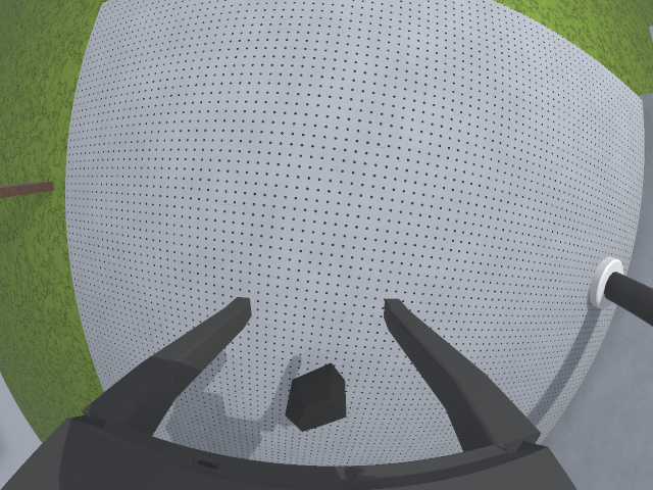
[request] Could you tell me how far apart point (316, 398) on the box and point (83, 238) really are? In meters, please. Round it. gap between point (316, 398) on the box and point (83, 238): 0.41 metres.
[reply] 0.41
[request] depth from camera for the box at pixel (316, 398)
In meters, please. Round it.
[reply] 0.28
